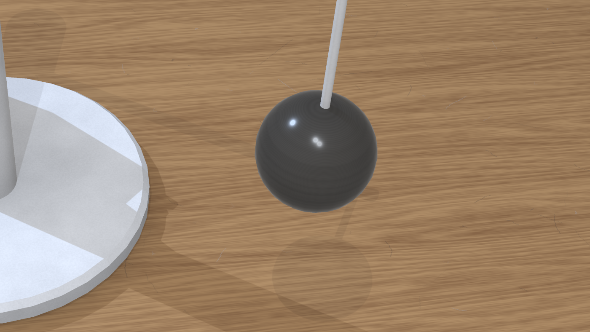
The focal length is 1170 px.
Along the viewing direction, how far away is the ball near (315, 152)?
Around 15.2 inches.
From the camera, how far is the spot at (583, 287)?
Around 22.9 inches.
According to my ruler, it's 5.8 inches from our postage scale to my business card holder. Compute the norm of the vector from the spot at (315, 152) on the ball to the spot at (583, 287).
Around 9.7 inches.
